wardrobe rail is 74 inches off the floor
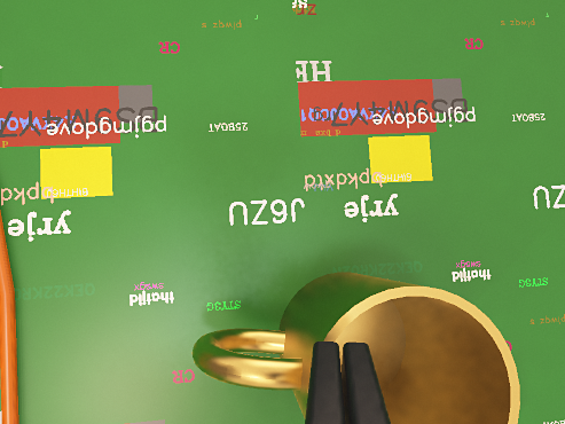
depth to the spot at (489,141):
10.3 inches
